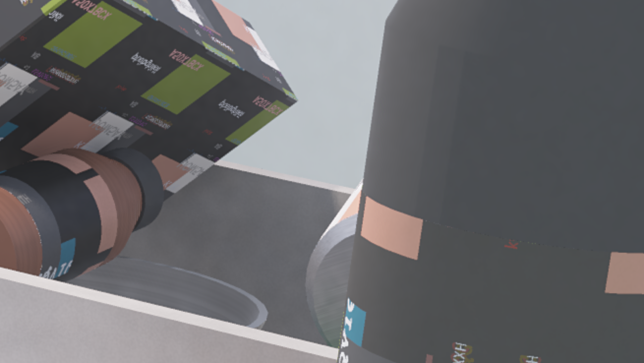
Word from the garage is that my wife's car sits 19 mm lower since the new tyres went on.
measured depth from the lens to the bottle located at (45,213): 858 mm.
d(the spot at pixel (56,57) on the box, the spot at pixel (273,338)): 165 mm.
